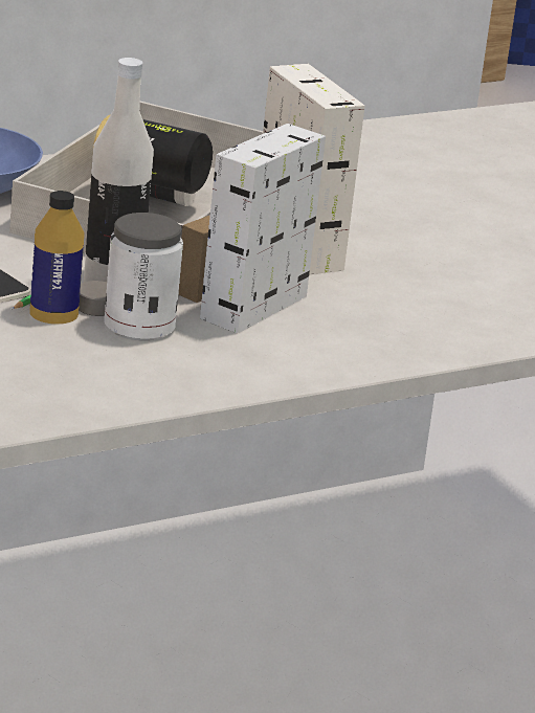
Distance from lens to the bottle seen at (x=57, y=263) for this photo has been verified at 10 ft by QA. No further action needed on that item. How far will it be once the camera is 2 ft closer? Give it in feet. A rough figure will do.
8 ft
